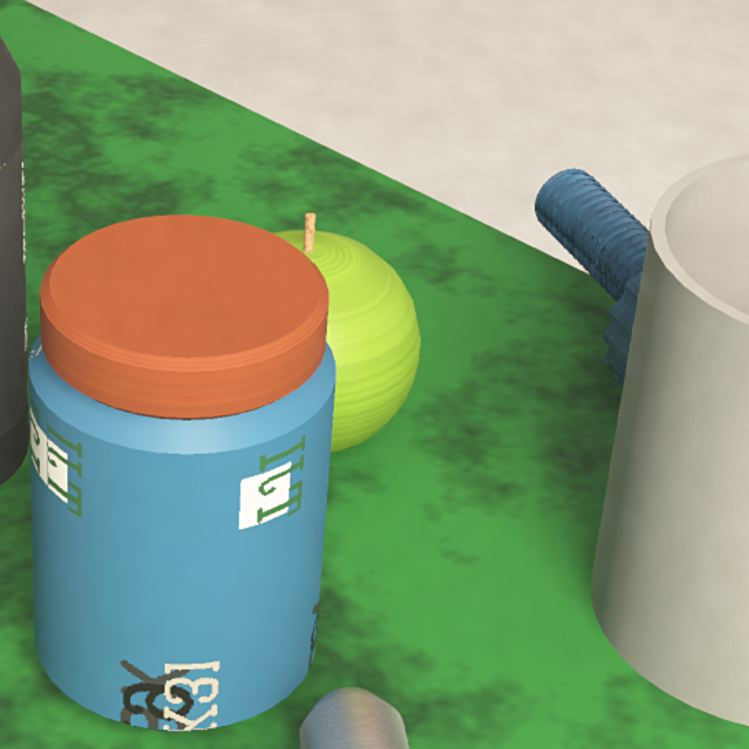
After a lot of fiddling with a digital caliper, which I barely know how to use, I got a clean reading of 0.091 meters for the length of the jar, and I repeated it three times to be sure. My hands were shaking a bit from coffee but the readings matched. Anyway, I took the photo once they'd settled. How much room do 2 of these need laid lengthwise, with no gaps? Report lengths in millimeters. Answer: 182
